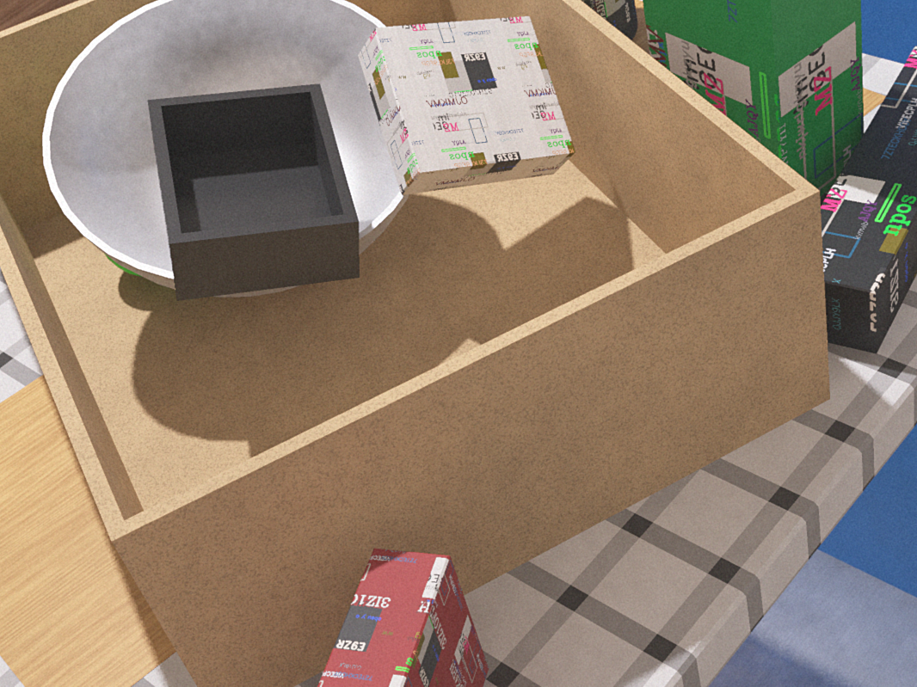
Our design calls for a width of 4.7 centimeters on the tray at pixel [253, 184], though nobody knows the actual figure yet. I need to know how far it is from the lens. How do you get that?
True size ≈ 8.3 cm
Edges: (162, 200), (346, 177)
Size in the image = √((346 − 162)² + (200 − 177)²) = 185 px
Focal length ≈ 1460 px
Distance from the camera = focal length × true size ÷ size in the image = 1460 × 8.3 ÷ 185 = 65.5 cm
